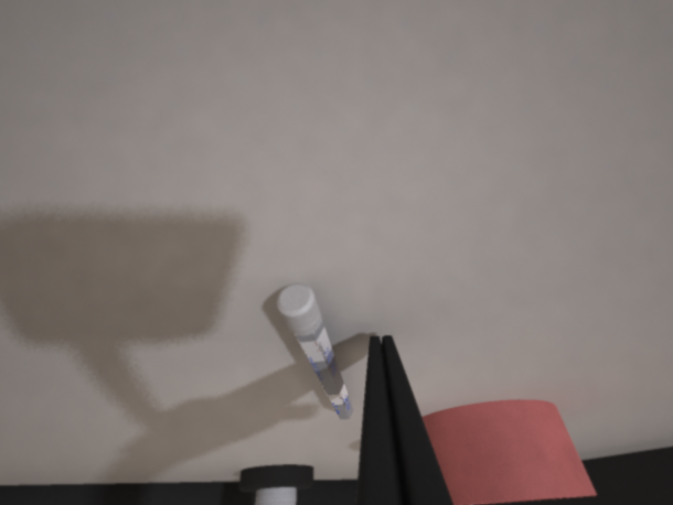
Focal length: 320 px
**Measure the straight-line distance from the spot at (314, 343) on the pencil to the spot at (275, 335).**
0.022 m.

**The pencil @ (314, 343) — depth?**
0.096 m.

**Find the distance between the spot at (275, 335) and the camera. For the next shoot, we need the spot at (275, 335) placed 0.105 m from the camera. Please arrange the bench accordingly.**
0.112 m.

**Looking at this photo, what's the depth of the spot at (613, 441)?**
0.371 m.

